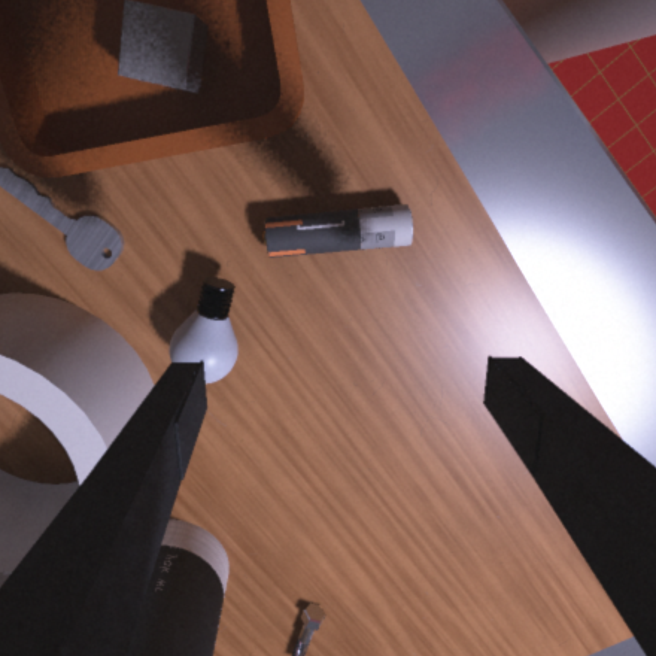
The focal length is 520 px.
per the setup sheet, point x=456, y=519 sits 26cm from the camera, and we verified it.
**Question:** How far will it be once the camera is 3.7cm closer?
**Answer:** 22.3cm

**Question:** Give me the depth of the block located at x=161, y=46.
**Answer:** 15.7cm

